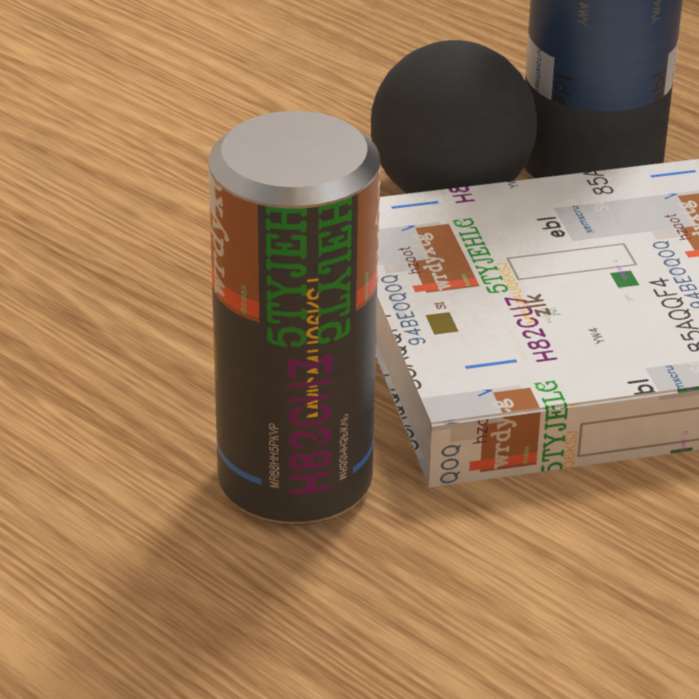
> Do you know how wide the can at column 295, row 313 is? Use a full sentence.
For the can at column 295, row 313, the width is 0.052 m.
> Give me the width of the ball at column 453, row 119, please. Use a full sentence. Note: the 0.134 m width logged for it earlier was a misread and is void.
The ball at column 453, row 119 measures 0.064 m across.
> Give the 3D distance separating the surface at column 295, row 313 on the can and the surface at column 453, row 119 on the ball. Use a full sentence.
The 3D distance between the surface at column 295, row 313 on the can and the surface at column 453, row 119 on the ball comes to 0.196 m.
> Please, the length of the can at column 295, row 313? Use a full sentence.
The longest visible dimension of the can at column 295, row 313 is 0.139 m.
